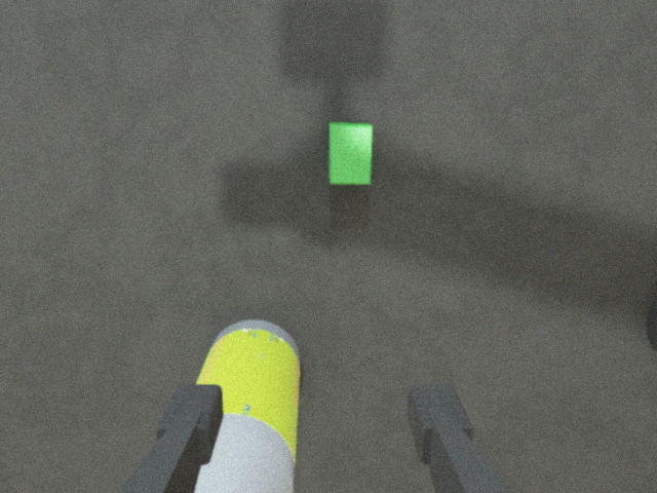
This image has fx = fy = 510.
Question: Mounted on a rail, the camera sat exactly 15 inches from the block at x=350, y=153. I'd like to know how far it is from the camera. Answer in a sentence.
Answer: It's 15 inches away.

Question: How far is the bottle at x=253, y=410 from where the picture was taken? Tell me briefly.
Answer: 13.1 inches from the camera.

